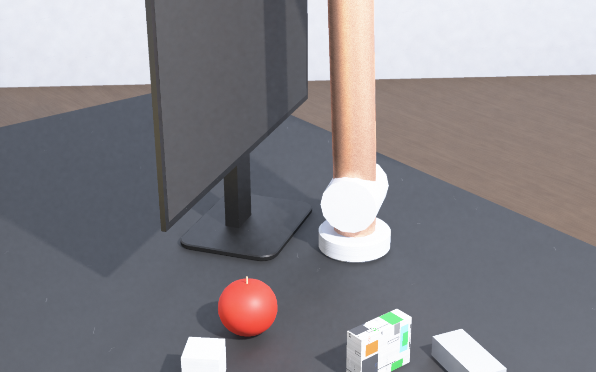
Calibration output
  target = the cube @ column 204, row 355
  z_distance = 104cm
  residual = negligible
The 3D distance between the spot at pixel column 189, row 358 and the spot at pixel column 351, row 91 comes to 41cm.
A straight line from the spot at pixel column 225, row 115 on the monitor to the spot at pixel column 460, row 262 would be 38cm long.
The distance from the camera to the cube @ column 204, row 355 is 104cm.
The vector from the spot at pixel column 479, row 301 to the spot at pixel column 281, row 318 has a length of 25cm.
